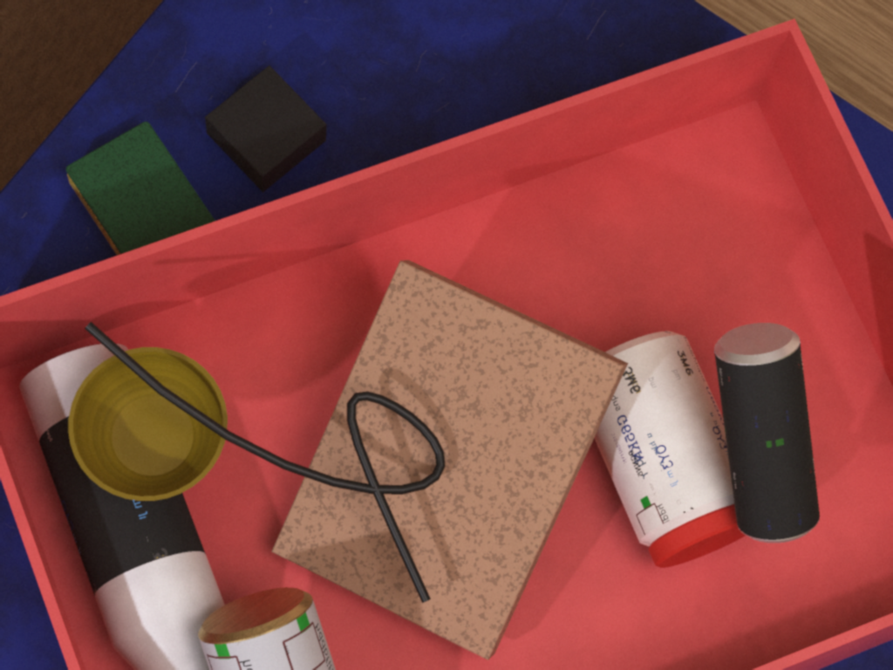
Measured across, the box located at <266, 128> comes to 0.07m.
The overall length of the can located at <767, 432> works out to 0.14m.
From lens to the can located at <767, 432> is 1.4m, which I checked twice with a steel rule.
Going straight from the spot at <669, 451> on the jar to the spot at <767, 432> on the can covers 0.09m.
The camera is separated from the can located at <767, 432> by 1.4m.
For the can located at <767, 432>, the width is 0.05m.
